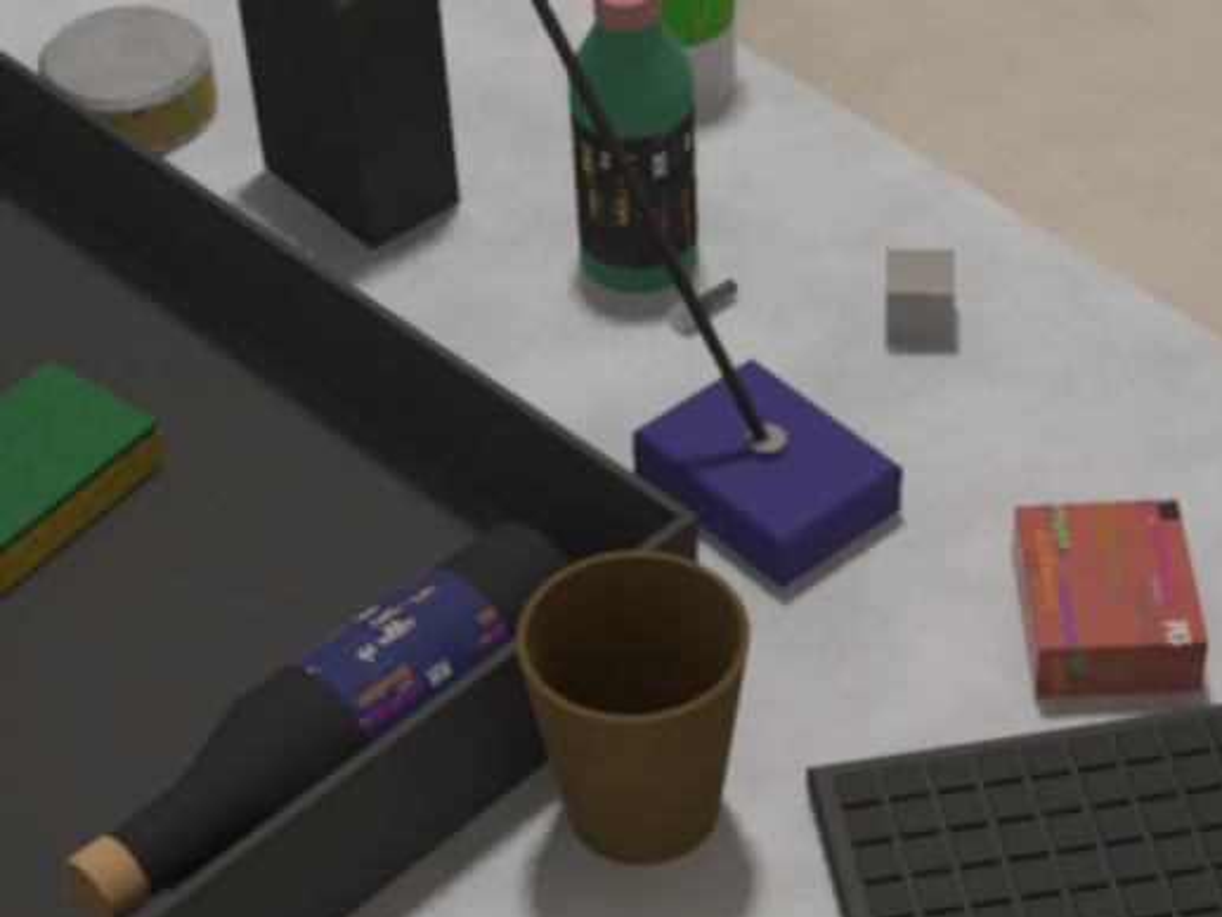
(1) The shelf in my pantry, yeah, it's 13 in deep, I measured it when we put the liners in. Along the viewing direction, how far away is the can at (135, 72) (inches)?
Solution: 58.8 in
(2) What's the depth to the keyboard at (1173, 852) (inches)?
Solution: 46.1 in
